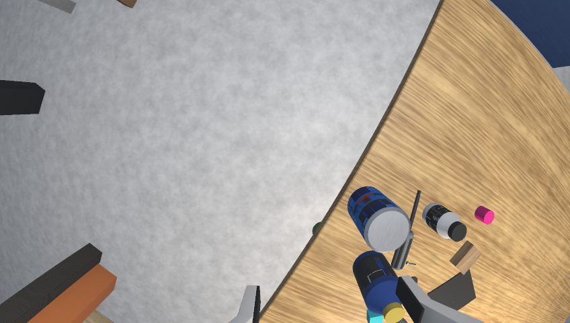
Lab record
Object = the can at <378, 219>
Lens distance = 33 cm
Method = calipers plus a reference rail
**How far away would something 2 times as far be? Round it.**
It works out to 66 cm.

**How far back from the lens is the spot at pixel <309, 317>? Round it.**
The camera is 49 cm from the spot at pixel <309, 317>.

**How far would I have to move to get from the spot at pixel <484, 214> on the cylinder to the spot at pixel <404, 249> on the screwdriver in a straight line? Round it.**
Straight line: 18 cm.

